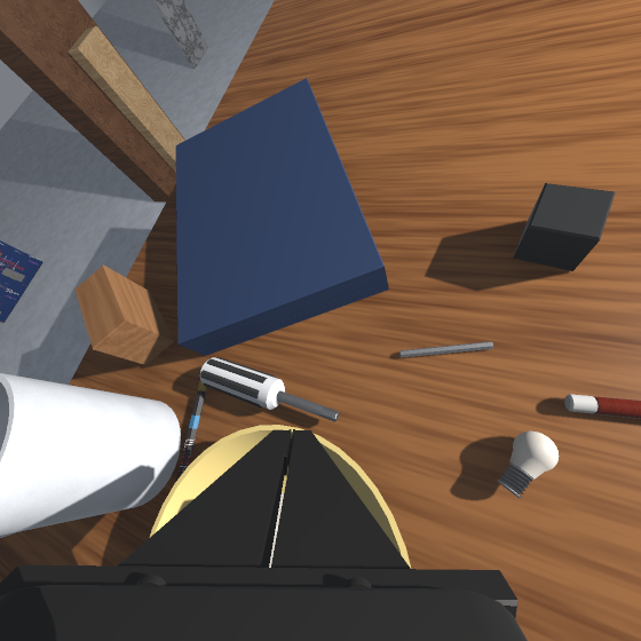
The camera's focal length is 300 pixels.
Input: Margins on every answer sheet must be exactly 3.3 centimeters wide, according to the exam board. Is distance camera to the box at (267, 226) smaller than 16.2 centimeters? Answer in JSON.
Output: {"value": false}
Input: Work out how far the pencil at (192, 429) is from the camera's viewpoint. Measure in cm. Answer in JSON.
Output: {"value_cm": 22.4}
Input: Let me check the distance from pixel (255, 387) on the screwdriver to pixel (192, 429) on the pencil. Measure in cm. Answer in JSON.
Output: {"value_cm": 6.7}
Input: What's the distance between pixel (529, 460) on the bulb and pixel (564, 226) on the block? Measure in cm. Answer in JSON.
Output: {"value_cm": 13.1}
